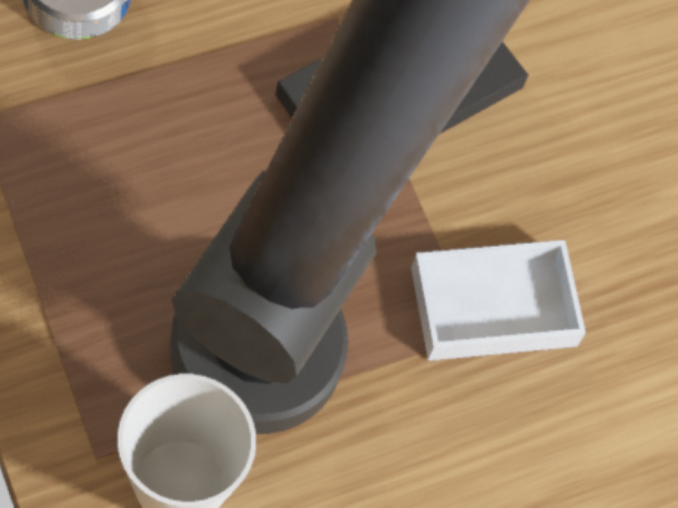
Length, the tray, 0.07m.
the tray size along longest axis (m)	0.07
